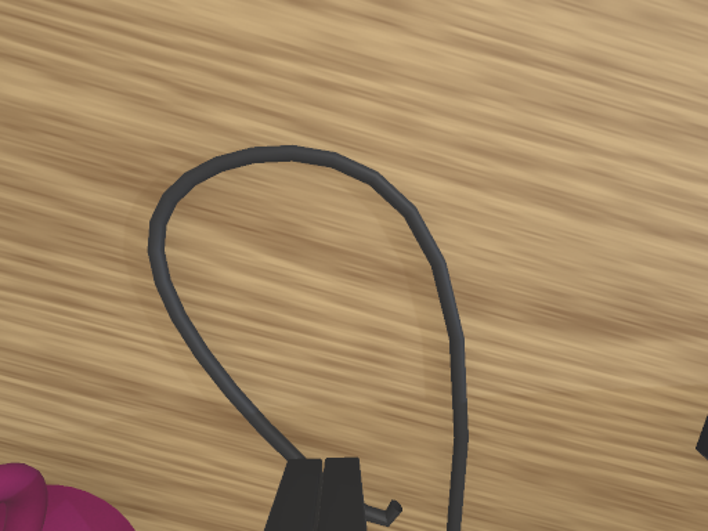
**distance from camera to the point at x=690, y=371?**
The camera is 13.8 cm from the point at x=690, y=371.

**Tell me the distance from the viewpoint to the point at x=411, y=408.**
Close to 14 cm.

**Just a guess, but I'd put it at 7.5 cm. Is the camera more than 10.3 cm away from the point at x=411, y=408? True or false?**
true

